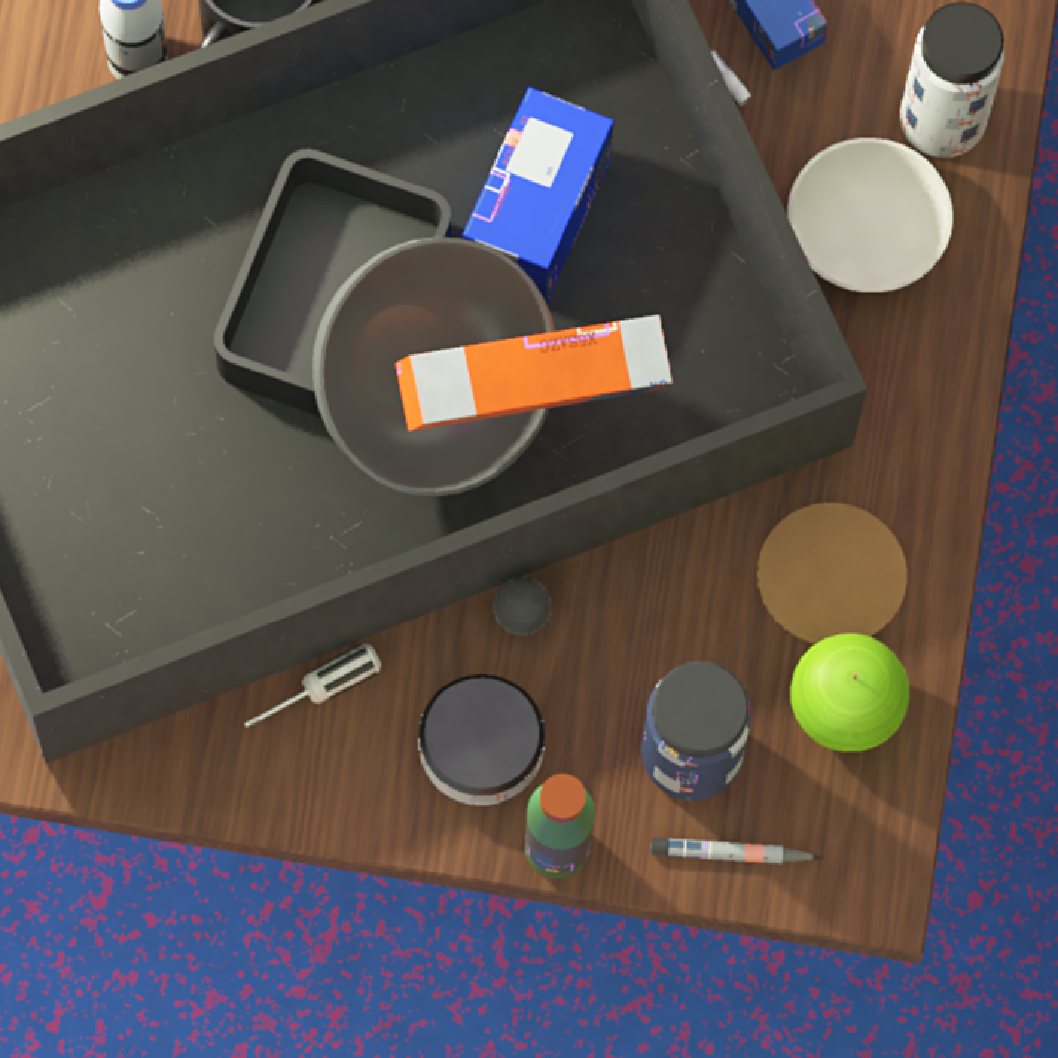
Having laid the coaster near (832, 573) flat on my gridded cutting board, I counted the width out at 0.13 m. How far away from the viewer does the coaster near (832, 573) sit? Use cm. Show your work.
Real size ≈ 13.0 cm (given)
Edge pixels: (757, 582), (905, 562)
Size in the image = √((905 - 757)² + (582 - 562)²) = 149 px
Focal length ≈ 5070 px
Distance = focal length × real size / size in the image = 5070 × 13.0 / 149 = 442.3 cm
